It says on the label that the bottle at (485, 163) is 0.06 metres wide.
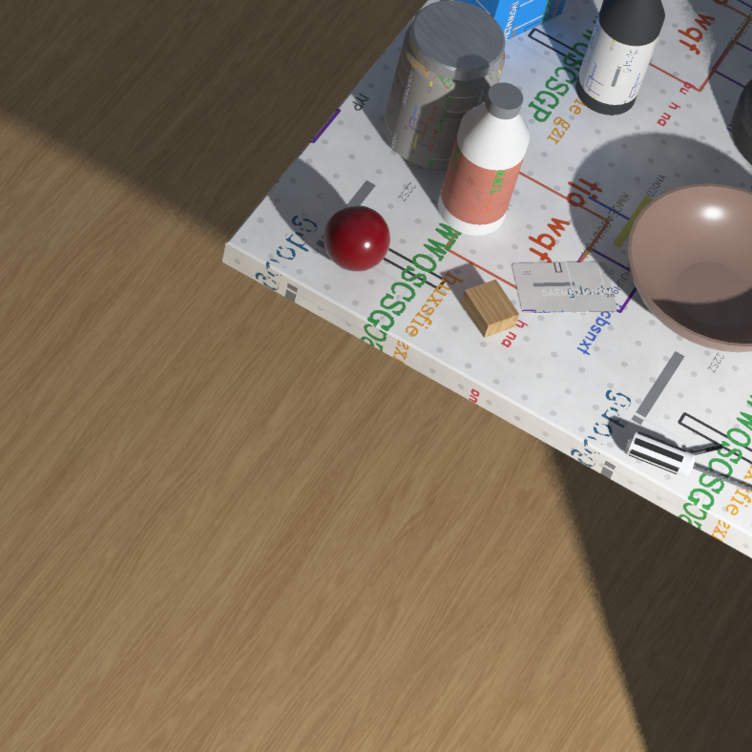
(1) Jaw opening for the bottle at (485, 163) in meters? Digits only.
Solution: 0.06
